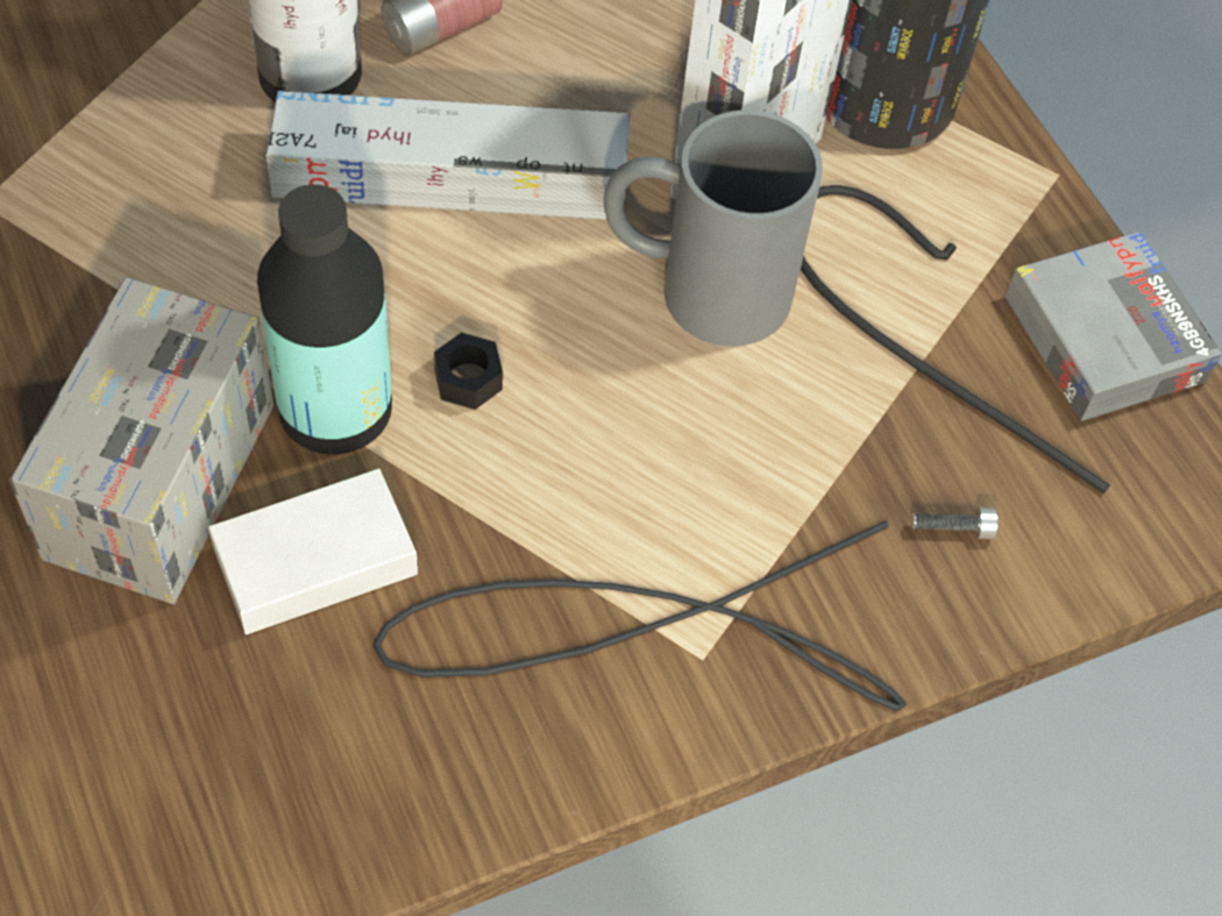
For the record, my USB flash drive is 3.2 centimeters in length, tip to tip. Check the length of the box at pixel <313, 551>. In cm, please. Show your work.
Depth ~ 91.1 cm
Opposite edges: (226, 580), (401, 519)
Apparent span = sqrt((401 - 226)**2 + (580 - 519)**2) = 185 px
Focal length ~ 1940 px
Real span = depth * apparent span / focal length = 91.1 * 185 / 1940 = 8.7 cm
